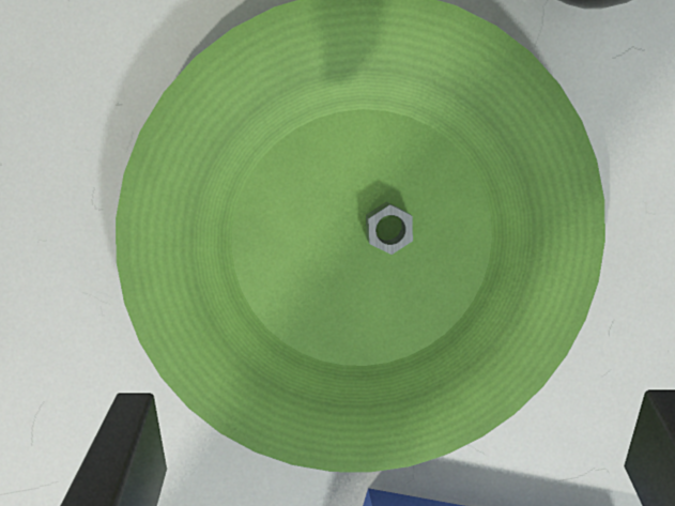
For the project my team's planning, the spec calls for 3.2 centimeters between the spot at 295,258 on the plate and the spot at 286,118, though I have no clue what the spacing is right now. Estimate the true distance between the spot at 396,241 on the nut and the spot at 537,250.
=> Roughly 4.3 centimeters.
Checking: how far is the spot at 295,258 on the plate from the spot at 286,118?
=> About 4.2 centimeters apart.
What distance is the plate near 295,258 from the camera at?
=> Maybe 21.1 centimeters.
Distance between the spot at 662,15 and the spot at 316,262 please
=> roughly 12.7 centimeters
